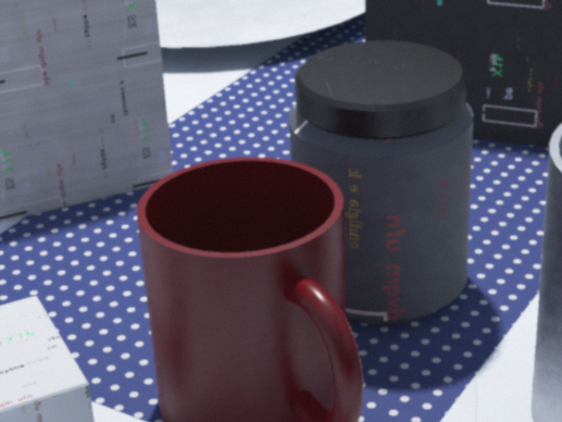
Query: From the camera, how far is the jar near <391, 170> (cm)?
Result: That's 48.1 centimetres.
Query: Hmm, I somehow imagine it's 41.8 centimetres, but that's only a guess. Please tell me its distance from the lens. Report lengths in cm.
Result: That's 48.1 centimetres.
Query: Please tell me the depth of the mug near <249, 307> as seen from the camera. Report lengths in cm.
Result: 41.9 centimetres from the camera.
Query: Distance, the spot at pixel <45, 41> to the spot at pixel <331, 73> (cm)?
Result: My estimate is 15.8 centimetres.
